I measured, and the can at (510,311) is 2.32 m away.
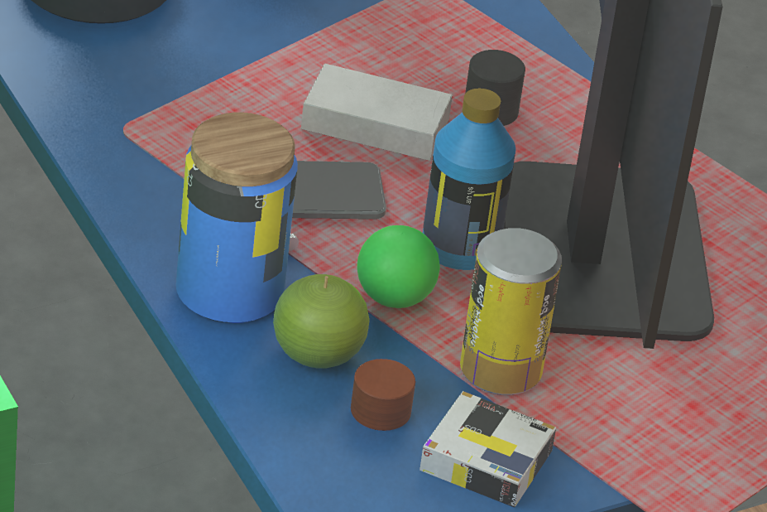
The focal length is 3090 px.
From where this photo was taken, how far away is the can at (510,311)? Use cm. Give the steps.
Distance ~ 232.0 cm, as given
No estimate is needed, so the answer is 232.0 cm.
